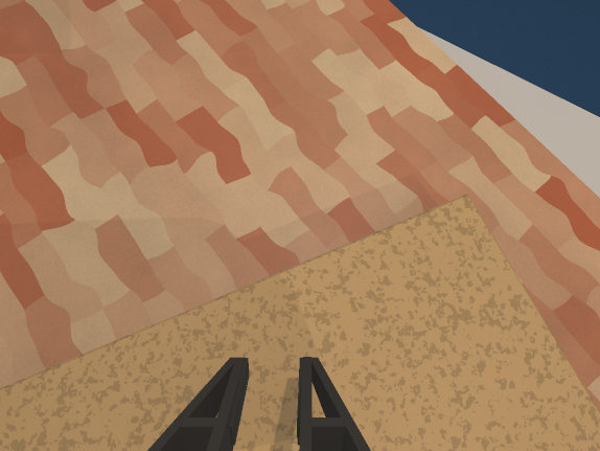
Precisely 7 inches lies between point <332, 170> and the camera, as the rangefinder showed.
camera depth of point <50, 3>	8 inches
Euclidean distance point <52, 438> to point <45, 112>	5 inches
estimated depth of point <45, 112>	7 inches
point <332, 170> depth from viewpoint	7 inches
